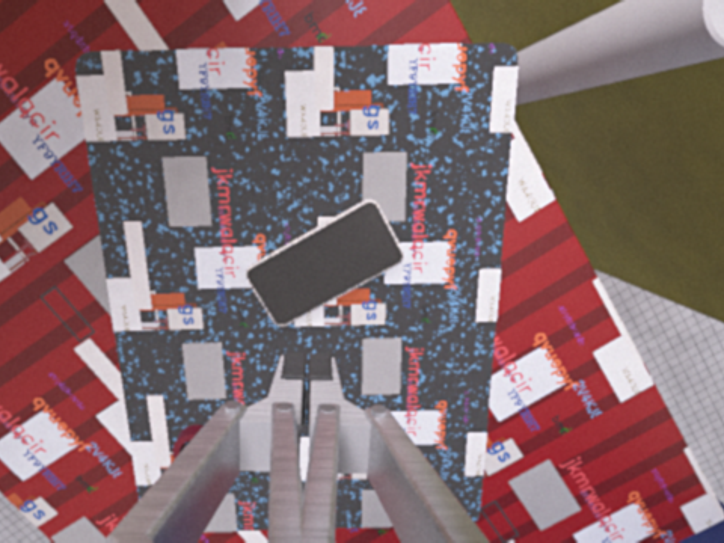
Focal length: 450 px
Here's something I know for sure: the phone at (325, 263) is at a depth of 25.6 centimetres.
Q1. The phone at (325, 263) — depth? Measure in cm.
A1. 25.6 centimetres

